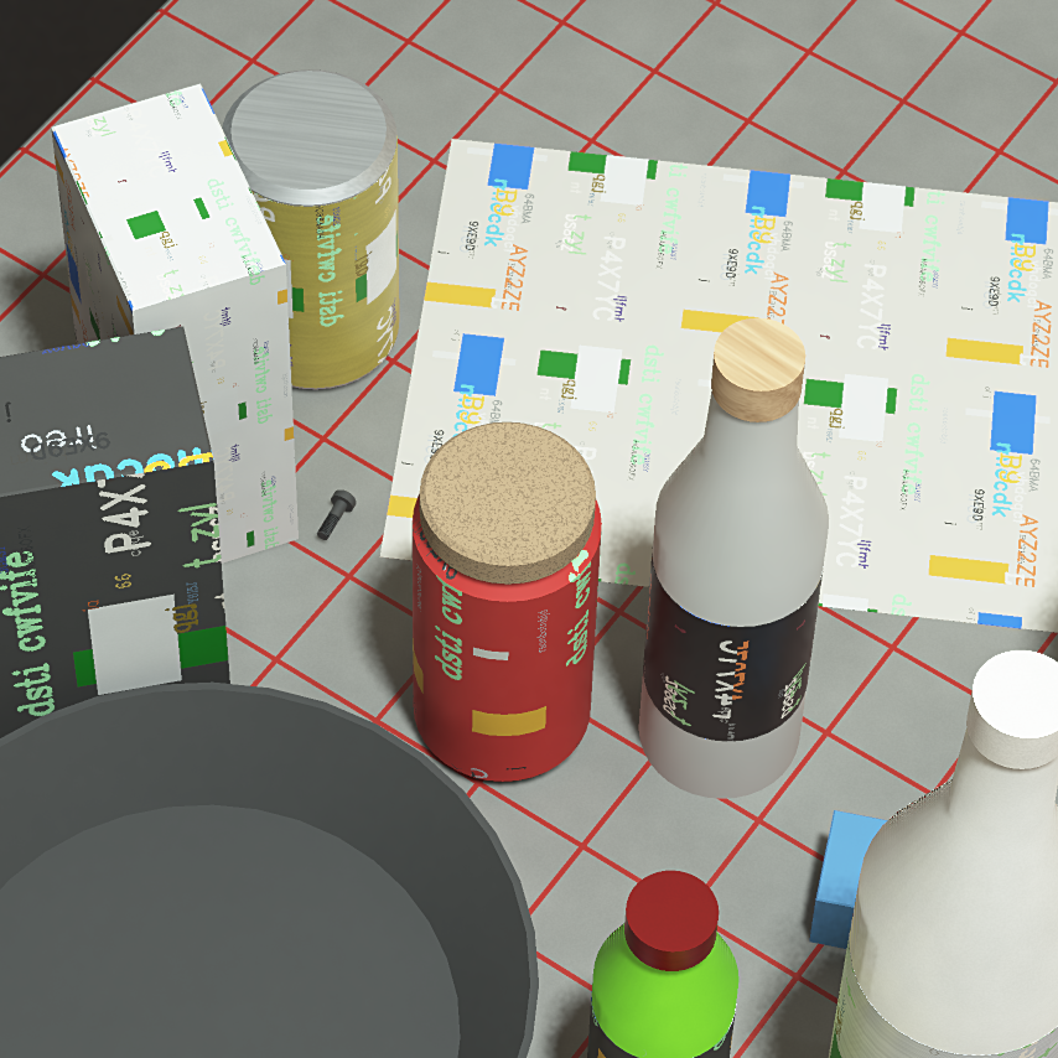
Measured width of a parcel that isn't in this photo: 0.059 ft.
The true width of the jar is 0.2 ft.
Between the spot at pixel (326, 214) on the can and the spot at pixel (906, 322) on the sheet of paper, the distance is 0.8 ft.
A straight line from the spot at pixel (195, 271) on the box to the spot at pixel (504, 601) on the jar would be 0.5 ft long.
